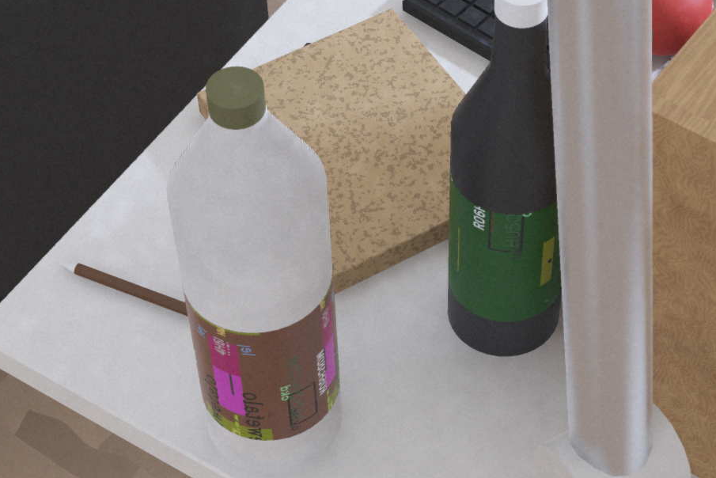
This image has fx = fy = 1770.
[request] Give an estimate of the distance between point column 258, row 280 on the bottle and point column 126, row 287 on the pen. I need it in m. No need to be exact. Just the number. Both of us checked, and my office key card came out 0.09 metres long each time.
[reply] 0.27
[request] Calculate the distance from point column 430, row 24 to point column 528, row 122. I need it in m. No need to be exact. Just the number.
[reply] 0.37
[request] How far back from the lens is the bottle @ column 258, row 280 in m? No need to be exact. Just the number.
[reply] 0.97
